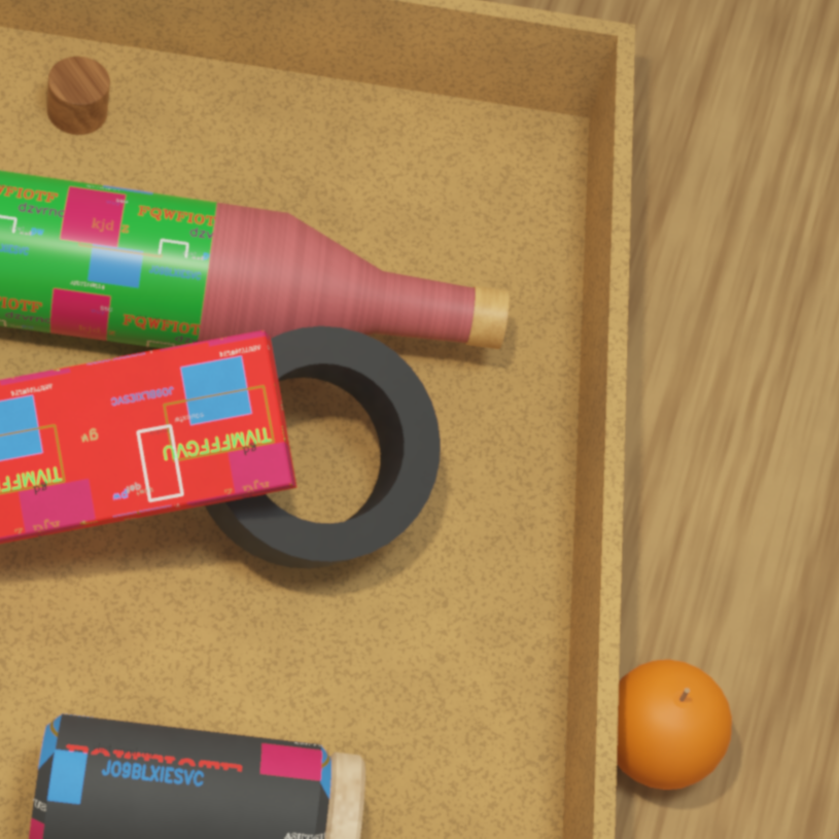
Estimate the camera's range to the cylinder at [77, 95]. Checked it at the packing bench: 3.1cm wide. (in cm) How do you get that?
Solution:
True span = 3.1 cm (your figure)
Endpoints: (47, 94), (108, 97)
Span in the image = √((108 − 47)² + (97 − 94)²) = 61 px
Focal length ≈ 2490 px
Distance from the camera = focal length × true span ÷ span in the image = 2490 × 3.1 ÷ 61 = 126.5 cm
